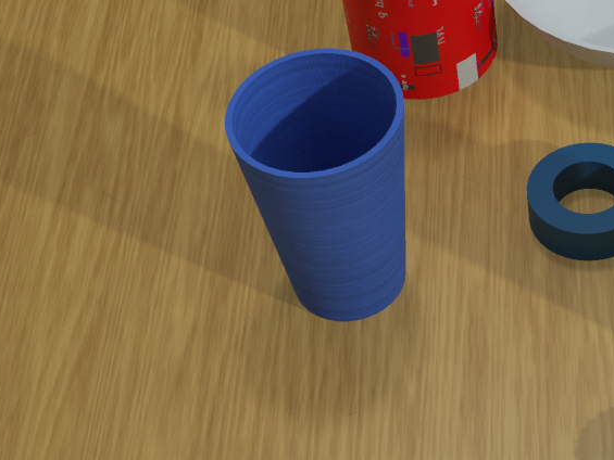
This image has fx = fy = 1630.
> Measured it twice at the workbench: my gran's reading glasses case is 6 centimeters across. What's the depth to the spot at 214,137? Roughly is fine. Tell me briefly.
It's about 82 centimeters away.
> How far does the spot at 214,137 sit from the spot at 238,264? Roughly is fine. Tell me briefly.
My estimate is 9 centimeters.
